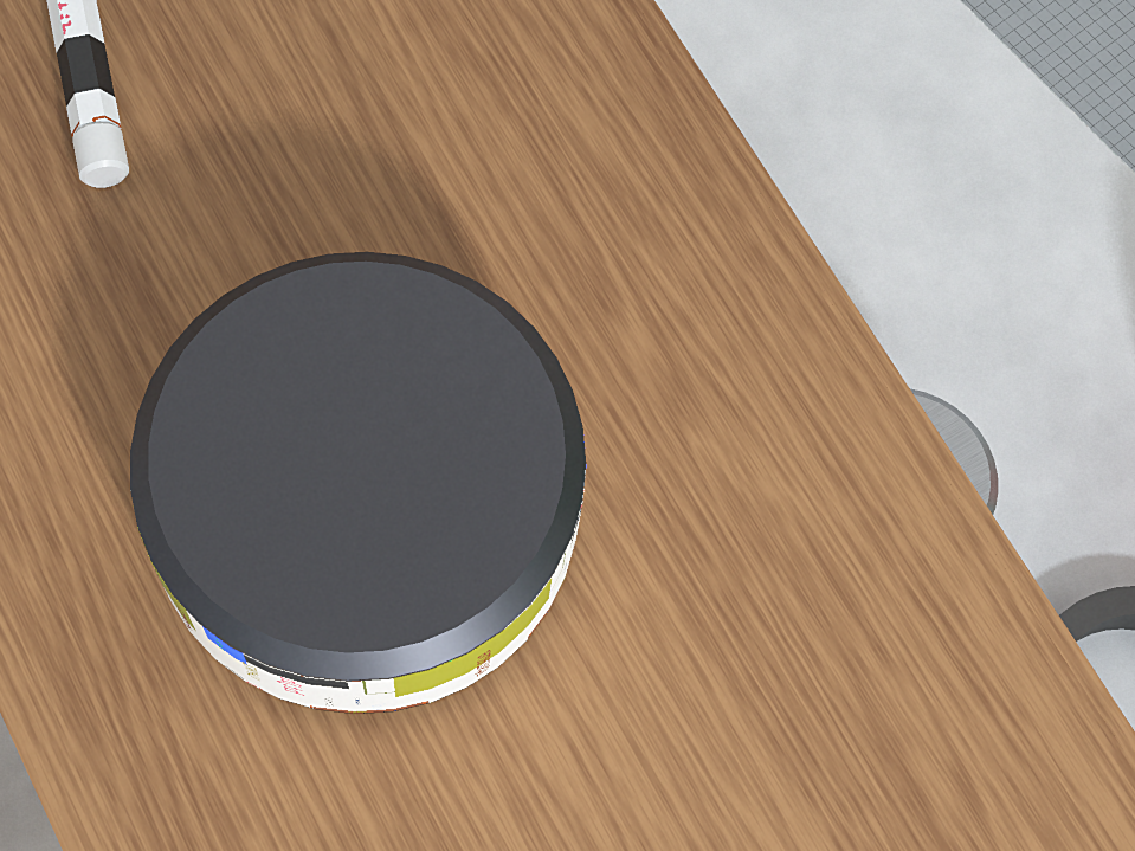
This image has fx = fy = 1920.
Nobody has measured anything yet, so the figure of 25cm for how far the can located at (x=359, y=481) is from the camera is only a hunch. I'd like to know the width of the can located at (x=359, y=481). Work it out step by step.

Depth: about 35.4 cm
Opposite edges: (130, 482), (584, 482)
Span in pixels = 584 - 130 = 454 px
True span = depth * span in pixels / focal length = 35.4 * 454 / 1920 = 8.4 cm
